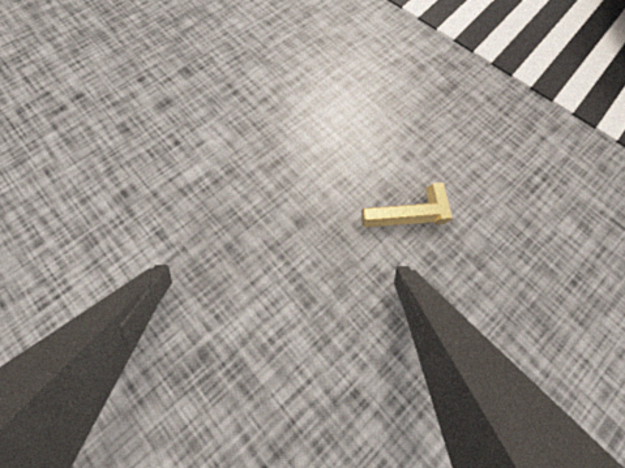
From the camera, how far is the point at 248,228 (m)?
0.128 m
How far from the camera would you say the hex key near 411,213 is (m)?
0.124 m
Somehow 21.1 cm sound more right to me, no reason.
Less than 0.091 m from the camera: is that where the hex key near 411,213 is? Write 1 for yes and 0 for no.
0
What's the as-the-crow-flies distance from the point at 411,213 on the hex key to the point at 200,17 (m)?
0.147 m
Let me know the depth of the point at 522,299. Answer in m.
0.121 m
